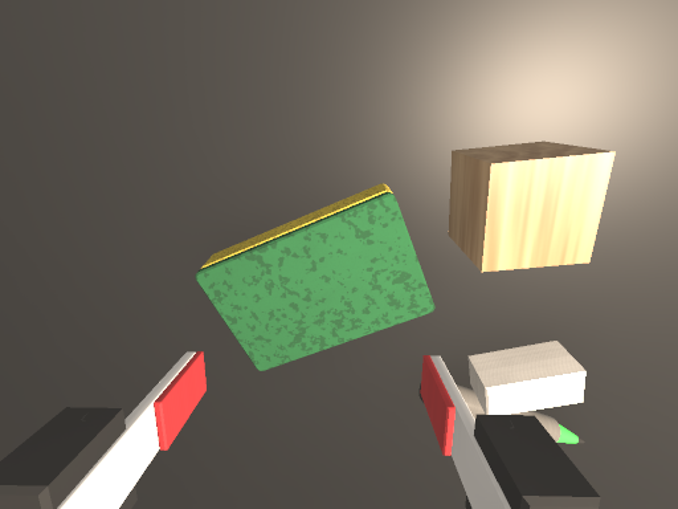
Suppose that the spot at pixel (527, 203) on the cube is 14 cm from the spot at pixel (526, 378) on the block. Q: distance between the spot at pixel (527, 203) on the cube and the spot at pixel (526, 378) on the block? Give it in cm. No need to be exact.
14 cm.
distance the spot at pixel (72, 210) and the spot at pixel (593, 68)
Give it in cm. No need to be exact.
Approximately 32 cm.
